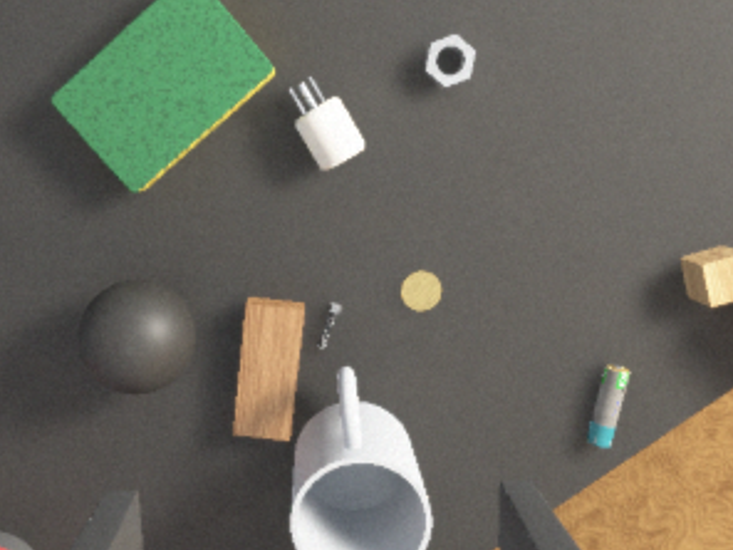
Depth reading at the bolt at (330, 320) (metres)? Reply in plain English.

Depth: 0.444 m.

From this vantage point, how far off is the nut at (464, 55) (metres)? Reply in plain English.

It's about 0.413 m away.

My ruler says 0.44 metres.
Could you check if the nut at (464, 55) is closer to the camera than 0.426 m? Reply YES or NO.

NO

